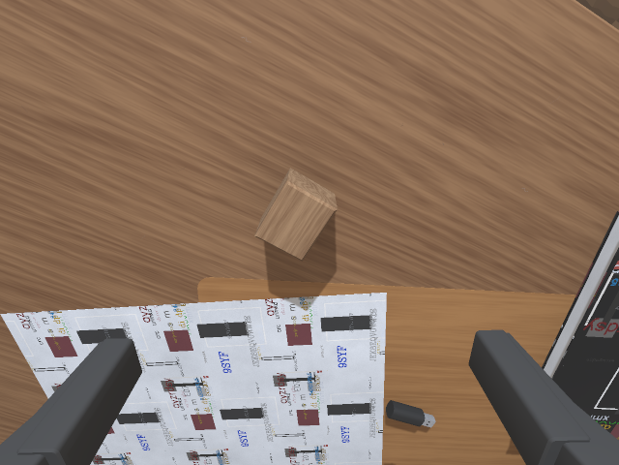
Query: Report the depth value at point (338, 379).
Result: about 11.2 in
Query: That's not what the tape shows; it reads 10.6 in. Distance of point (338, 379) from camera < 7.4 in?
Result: no
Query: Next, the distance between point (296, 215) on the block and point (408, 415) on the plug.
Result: about 7.9 in
